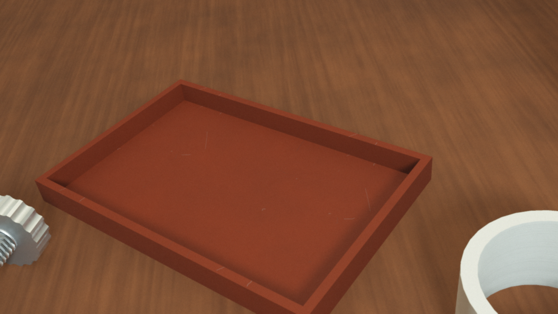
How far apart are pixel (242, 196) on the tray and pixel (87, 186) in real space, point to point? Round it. 5 inches
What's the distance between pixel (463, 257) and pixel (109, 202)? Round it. 10 inches
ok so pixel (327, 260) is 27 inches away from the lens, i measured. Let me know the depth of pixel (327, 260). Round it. 27 inches
